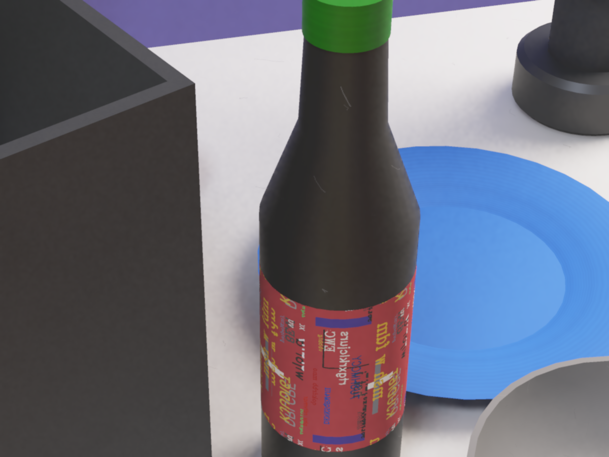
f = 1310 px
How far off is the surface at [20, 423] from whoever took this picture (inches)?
about 16.8 inches

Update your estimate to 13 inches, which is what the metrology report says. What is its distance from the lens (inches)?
13 inches

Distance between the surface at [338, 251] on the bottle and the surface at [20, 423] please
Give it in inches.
about 3.7 inches

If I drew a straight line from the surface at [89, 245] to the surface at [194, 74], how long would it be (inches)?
about 13.1 inches

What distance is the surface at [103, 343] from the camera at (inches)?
about 13.2 inches

